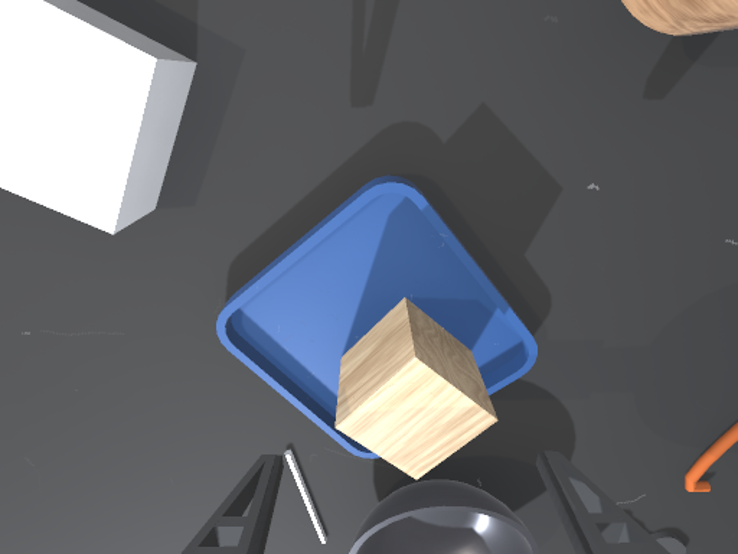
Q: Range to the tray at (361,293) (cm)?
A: about 15.5 centimeters
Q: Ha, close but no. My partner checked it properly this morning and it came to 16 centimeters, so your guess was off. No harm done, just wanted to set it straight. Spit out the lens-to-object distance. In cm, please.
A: 16 centimeters
